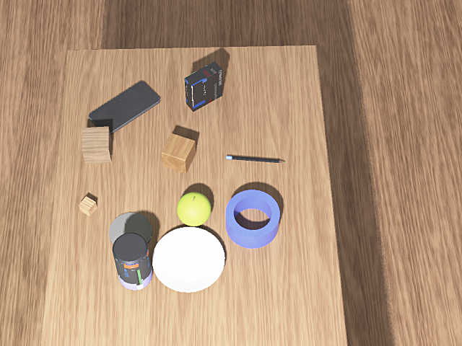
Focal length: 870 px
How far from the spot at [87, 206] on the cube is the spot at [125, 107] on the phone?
0.27 meters or so.
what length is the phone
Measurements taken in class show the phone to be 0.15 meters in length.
It's 0.15 meters, as stated.
